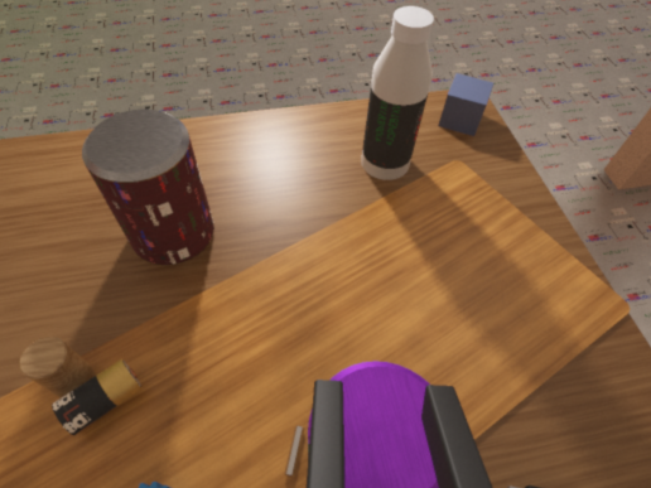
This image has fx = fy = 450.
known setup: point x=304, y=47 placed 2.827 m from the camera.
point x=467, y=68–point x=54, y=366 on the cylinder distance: 2.865 m.
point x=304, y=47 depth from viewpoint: 2.827 m.
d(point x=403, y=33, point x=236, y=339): 0.342 m.
